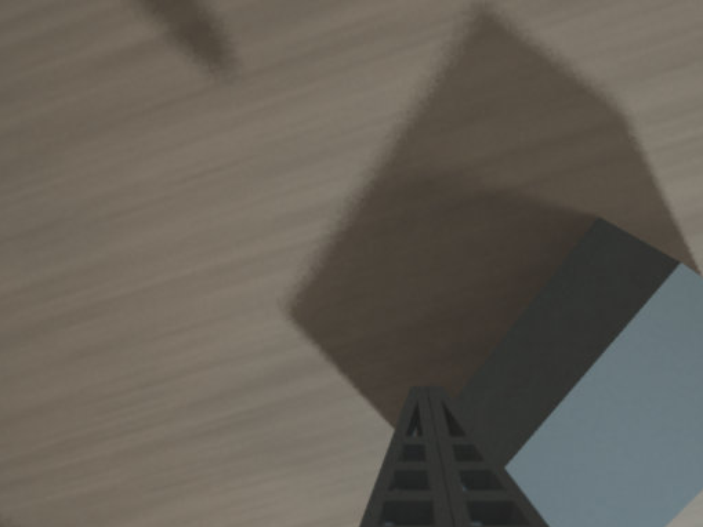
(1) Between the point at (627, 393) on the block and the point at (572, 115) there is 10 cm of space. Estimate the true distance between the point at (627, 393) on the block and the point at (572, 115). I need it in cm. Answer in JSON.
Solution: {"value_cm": 10}
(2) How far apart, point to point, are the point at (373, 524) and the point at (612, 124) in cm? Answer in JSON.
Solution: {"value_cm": 17}
